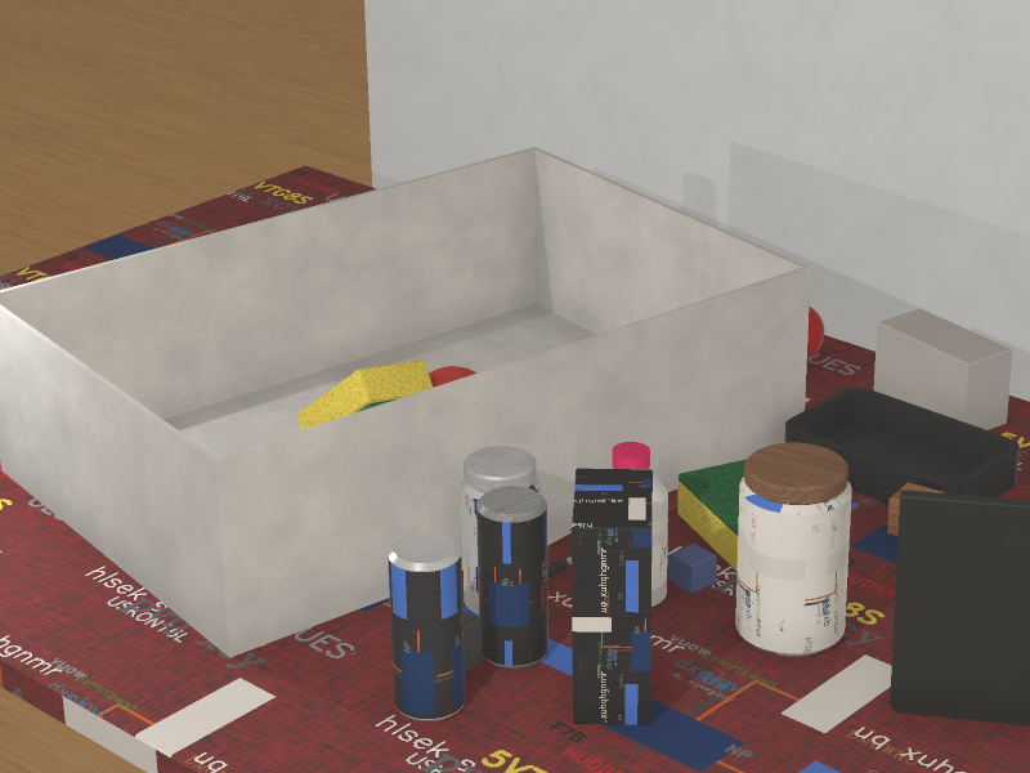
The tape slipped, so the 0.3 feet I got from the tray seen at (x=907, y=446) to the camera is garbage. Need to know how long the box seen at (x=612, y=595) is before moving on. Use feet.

0.6 feet

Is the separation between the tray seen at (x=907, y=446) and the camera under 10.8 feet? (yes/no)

yes

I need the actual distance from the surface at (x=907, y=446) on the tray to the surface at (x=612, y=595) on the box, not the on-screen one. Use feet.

1.7 feet

